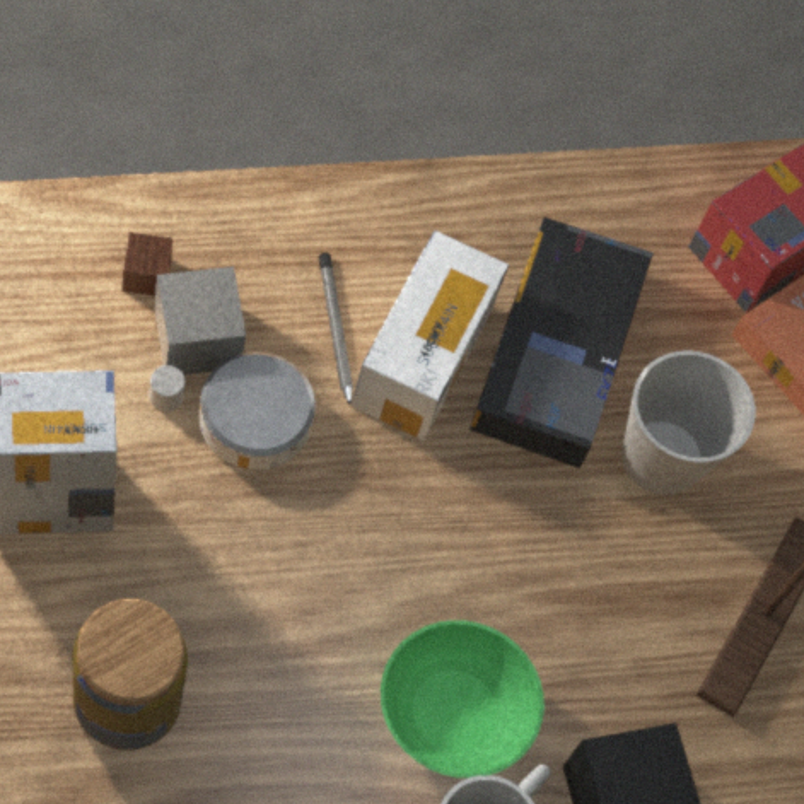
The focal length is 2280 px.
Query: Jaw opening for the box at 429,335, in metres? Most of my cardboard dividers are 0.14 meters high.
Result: 0.06
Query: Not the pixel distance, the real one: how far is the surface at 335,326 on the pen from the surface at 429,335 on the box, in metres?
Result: 0.1
